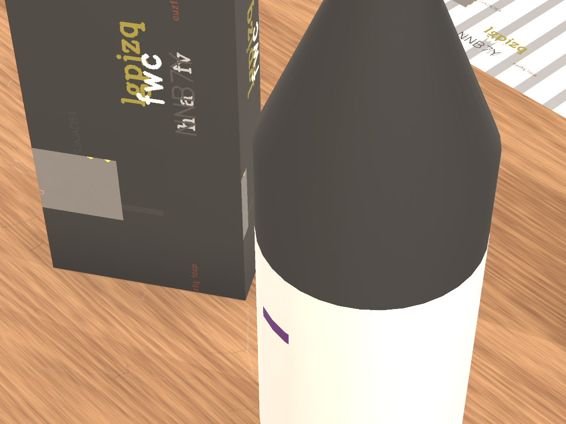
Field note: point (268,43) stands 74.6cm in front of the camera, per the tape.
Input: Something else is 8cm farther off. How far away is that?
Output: 82.6cm
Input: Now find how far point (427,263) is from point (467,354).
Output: Around 6.6cm
